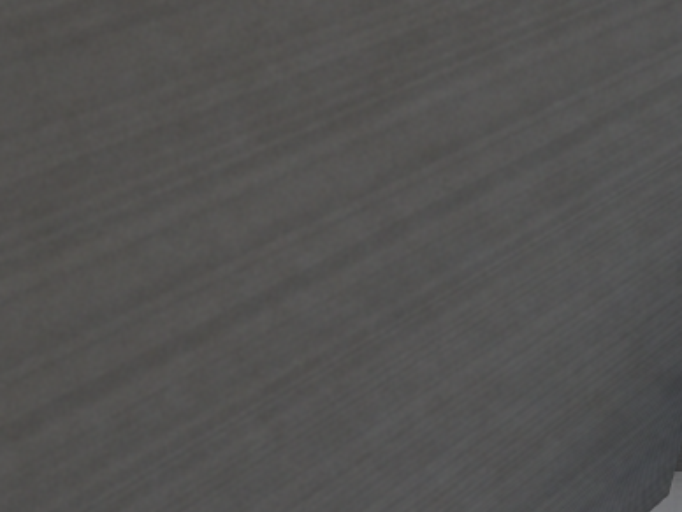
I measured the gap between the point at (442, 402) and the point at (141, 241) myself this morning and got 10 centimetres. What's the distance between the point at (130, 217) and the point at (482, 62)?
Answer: 7.4 centimetres
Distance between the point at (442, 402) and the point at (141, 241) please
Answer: 10 centimetres
